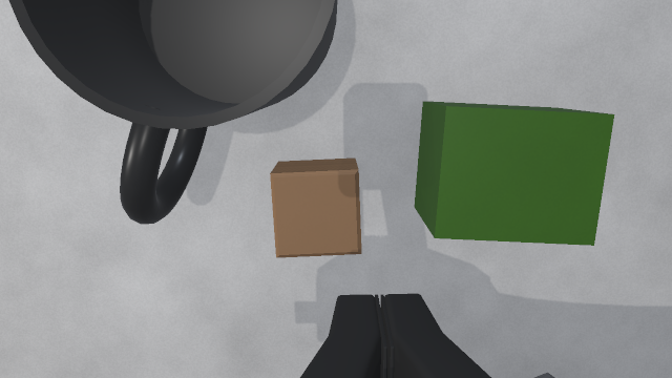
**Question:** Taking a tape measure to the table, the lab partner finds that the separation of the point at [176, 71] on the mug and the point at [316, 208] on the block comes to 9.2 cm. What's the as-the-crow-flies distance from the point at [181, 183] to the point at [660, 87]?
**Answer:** ~22.5 cm

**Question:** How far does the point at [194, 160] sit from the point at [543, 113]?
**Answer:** ~14.2 cm

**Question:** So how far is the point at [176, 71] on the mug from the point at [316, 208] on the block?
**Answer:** 9.2 cm

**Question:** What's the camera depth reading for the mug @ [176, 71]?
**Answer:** ~23.9 cm

